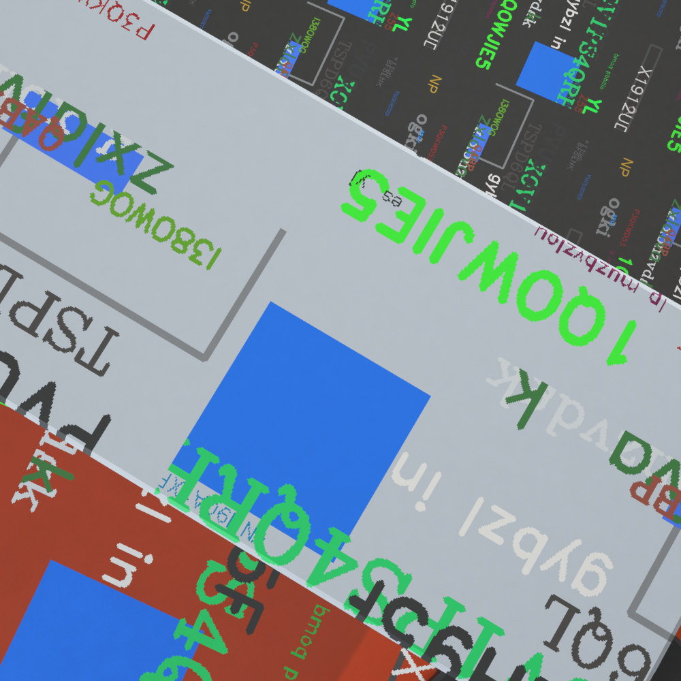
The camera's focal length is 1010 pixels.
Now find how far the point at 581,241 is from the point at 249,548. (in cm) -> About 107 centimetres.
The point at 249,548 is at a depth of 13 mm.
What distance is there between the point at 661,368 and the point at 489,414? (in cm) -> About 2.3 centimetres.
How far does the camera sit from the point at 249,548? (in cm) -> About 12.8 centimetres, going by the photo. Is 13 mm a typo?
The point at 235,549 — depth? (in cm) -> About 42.8 centimetres.
